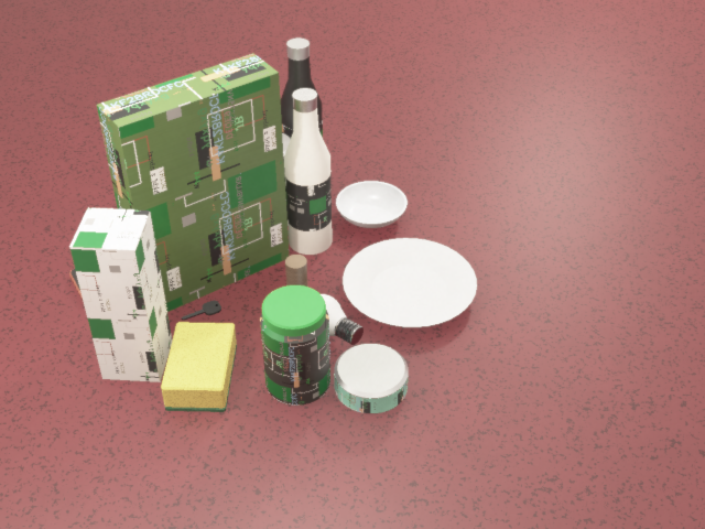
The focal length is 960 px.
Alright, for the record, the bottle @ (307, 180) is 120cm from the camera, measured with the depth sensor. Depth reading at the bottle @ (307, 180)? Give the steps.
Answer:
Distance = 120.0 cm (from the question)
Answer: 120.0 cm
